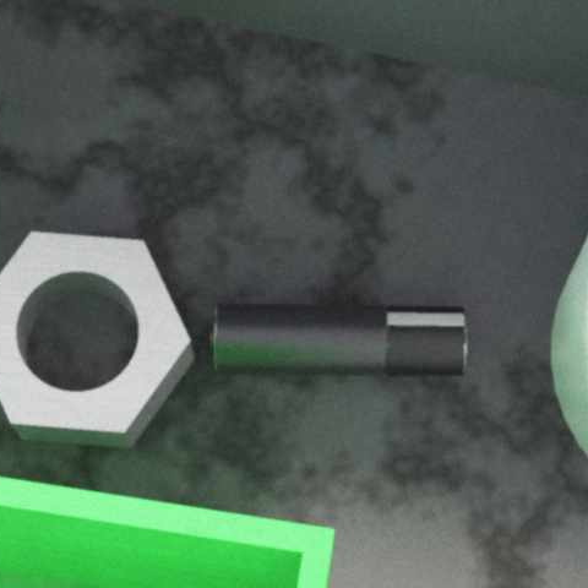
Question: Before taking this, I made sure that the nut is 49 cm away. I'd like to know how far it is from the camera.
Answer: Along the camera's viewing axis, the nut is 49 cm out.

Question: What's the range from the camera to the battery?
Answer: The depth of the battery is 49.1 cm.

